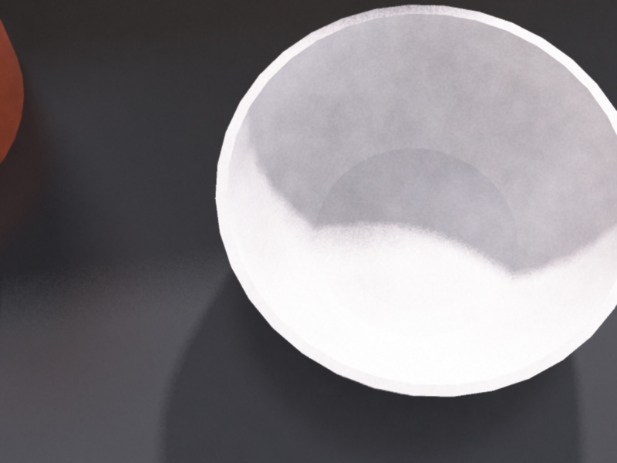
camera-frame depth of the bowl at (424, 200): 357 millimetres
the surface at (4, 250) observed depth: 354 millimetres
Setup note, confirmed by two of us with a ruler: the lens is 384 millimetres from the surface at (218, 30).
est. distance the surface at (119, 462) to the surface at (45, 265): 65 millimetres
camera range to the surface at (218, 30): 384 millimetres
